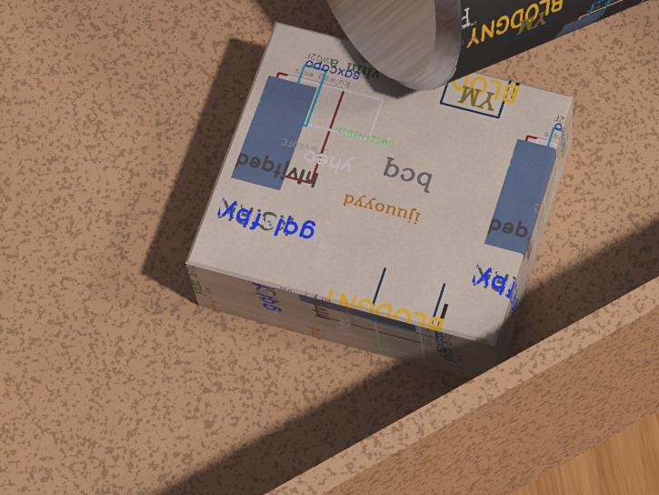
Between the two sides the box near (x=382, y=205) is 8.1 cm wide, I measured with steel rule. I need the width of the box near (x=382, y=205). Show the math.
Physical size: about 8.1 cm (as stated)
Answer: 8.1 cm
